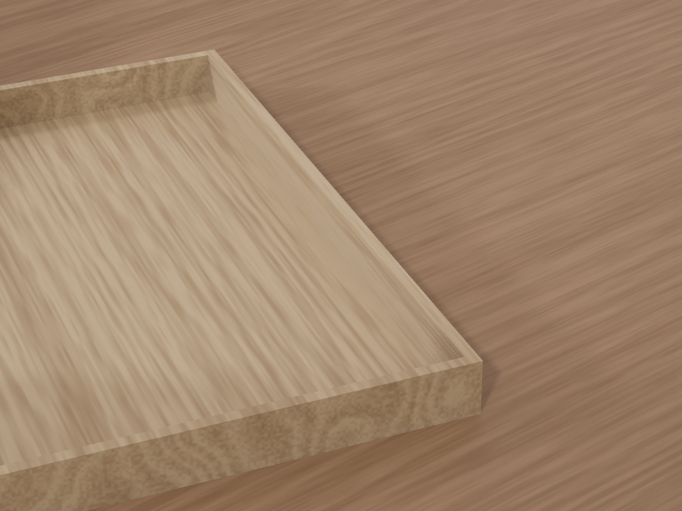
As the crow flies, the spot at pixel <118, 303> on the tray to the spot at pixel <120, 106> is 14 cm.
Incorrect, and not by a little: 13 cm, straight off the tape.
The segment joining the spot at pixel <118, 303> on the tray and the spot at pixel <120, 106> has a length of 13 cm.
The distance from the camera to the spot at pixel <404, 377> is 50 cm.
